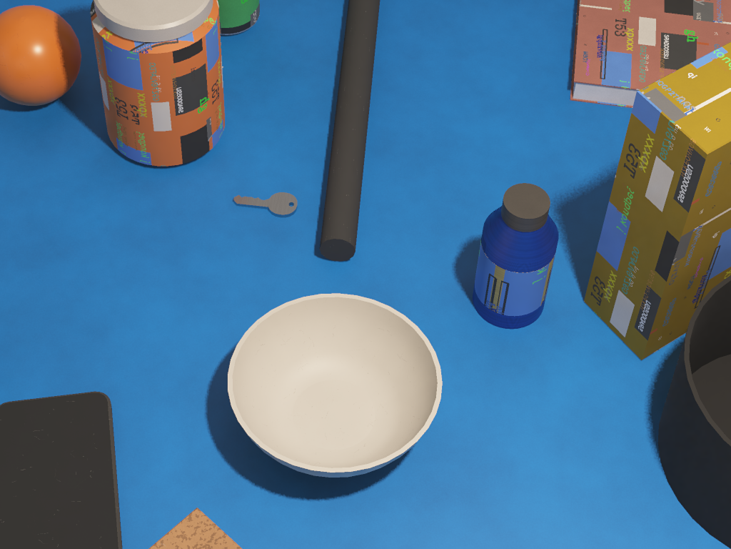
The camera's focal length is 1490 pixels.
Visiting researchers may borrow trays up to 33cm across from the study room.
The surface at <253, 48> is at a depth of 117cm.
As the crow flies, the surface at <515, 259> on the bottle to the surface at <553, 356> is 8cm.
